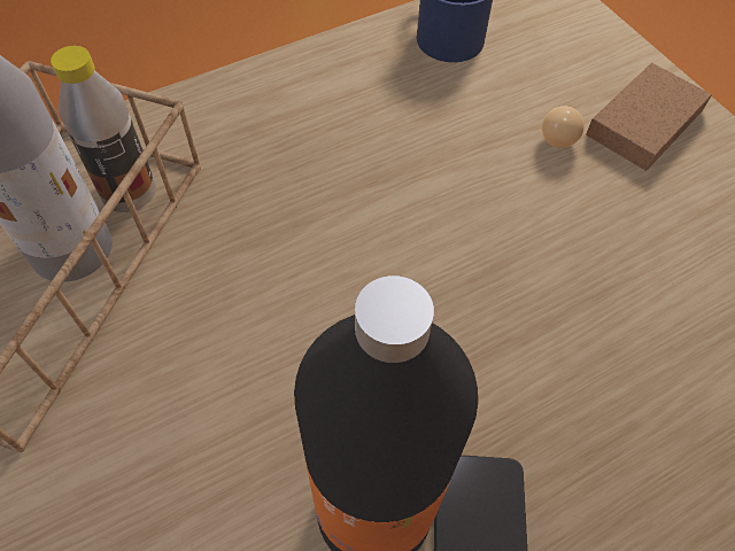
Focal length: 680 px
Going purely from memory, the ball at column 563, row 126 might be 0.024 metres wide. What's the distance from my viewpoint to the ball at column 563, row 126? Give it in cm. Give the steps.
Actual span ≈ 4.1 cm
Edge pixels: (542, 126), (583, 126)
Span in the image = 583 - 542 = 41 px
Depth = focal length · actual span / span in the image = 680 · 4.1 / 41 = 68.0 cm
